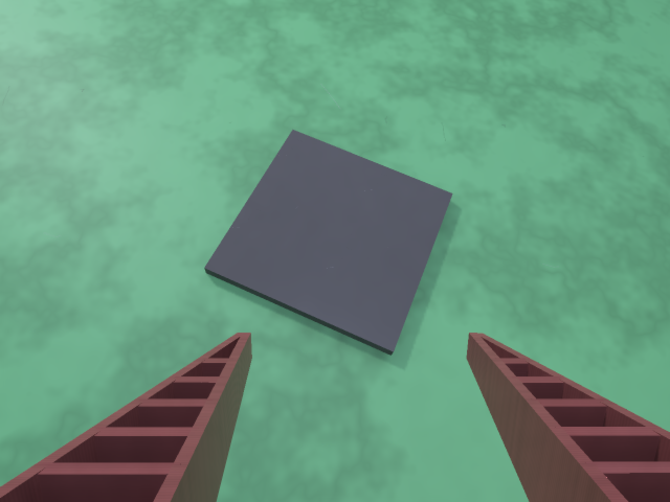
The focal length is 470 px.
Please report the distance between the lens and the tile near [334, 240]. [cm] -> The camera depth at the tile near [334, 240] is 23.4 centimetres.
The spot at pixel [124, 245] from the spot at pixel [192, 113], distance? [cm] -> From the spot at pixel [124, 245] to the spot at pixel [192, 113] it is 9 centimetres.
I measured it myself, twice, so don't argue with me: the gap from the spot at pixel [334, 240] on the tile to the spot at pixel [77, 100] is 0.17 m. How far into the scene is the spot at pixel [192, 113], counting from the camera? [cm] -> The distance between the lens and the spot at pixel [192, 113] is 27 centimetres.
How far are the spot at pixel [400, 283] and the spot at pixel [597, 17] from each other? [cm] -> From the spot at pixel [400, 283] to the spot at pixel [597, 17] it is 28.1 centimetres.
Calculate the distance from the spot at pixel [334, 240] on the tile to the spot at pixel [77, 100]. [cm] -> The distance from the spot at pixel [334, 240] on the tile to the spot at pixel [77, 100] is 17 centimetres.
